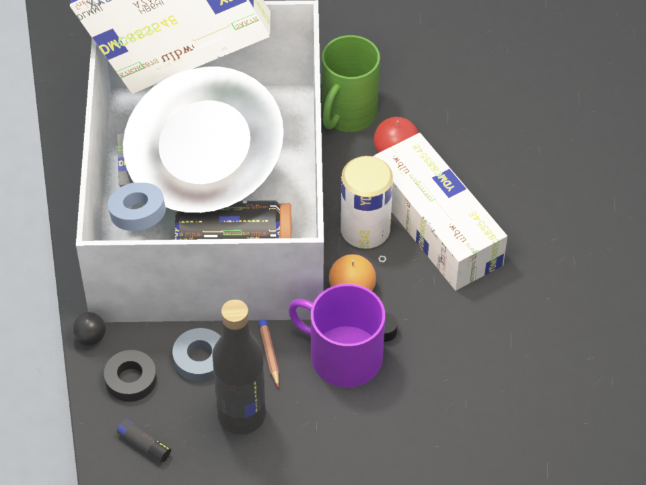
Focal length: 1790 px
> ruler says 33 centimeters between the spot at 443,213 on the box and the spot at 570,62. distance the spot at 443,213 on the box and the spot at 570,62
Taking depth into account, the spot at 443,213 on the box and the spot at 570,62 are 33 centimeters apart.
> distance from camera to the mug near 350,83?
In camera coordinates, the mug near 350,83 has a depth of 208 centimeters.
